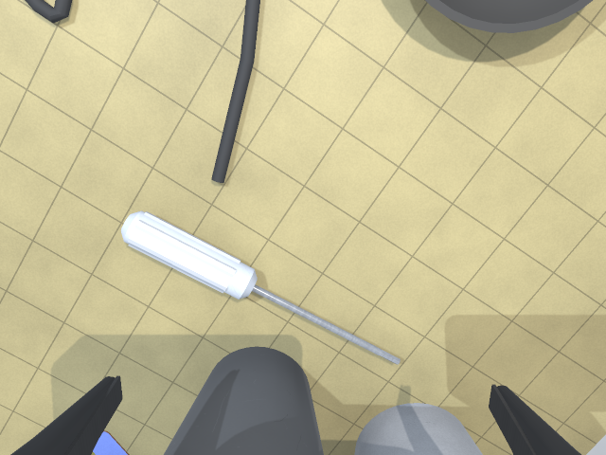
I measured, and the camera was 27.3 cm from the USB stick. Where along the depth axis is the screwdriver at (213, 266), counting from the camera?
about 19.9 cm
